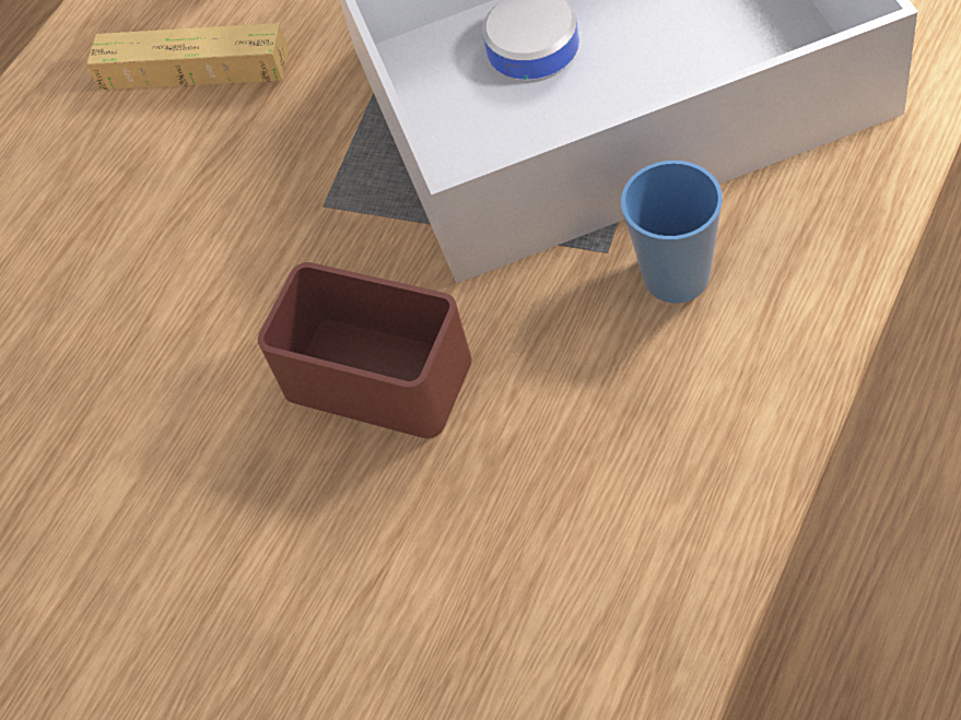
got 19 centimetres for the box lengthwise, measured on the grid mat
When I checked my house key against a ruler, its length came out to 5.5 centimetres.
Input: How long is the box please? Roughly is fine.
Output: 19 centimetres
